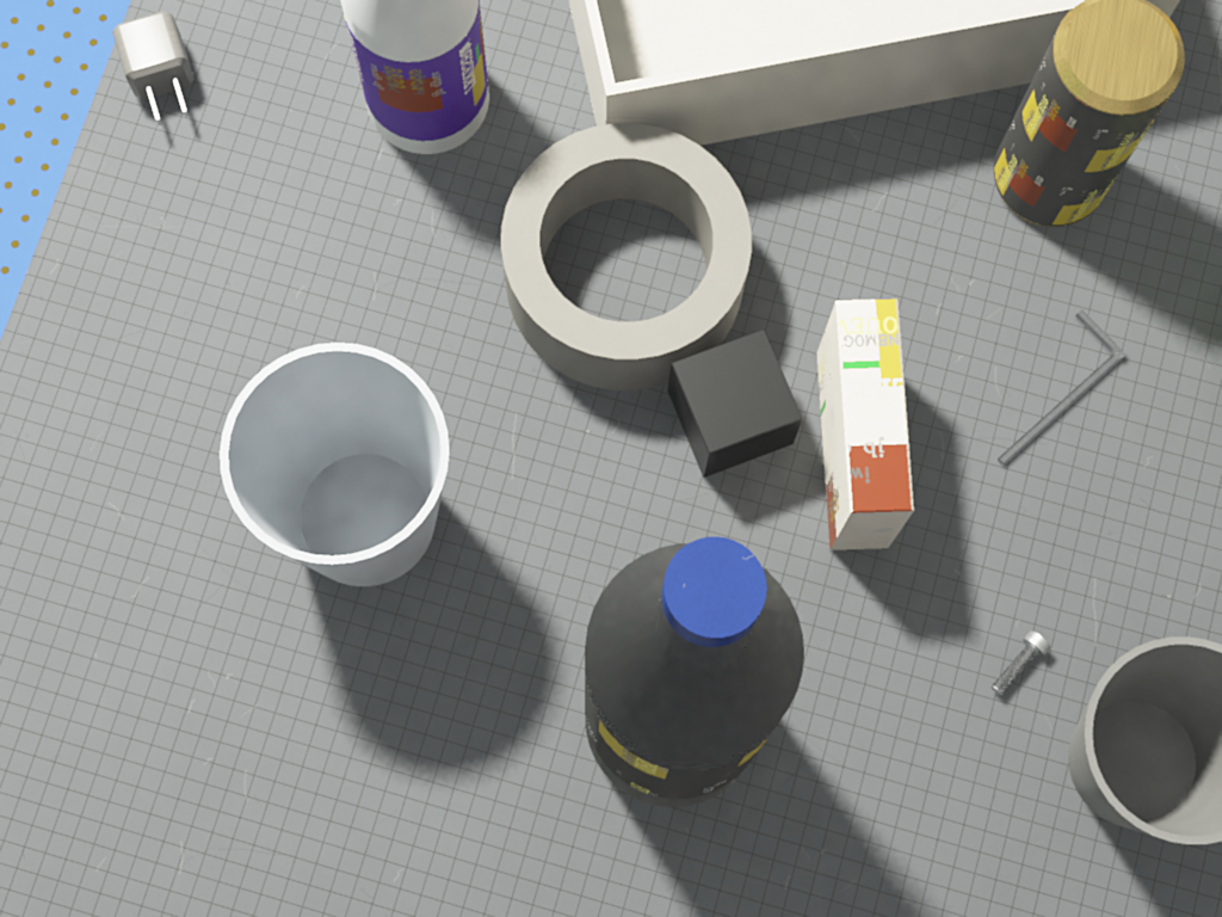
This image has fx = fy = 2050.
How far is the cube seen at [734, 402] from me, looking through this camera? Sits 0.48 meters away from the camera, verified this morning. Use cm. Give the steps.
Depth = 48.0 cm (from the question)
There's nothing to calculate: the depth is 48.0 cm.
